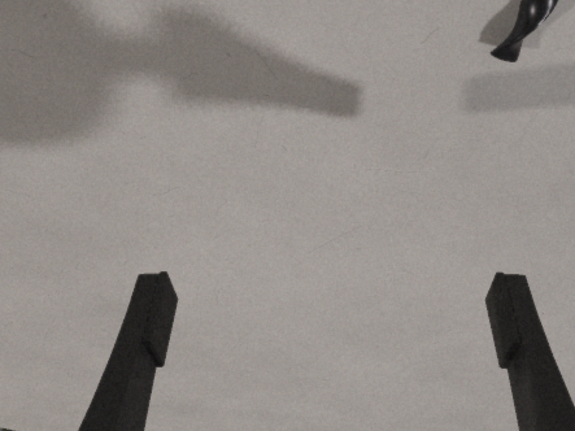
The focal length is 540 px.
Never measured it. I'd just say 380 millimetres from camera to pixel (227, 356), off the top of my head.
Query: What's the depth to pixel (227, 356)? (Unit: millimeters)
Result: ~301 millimetres
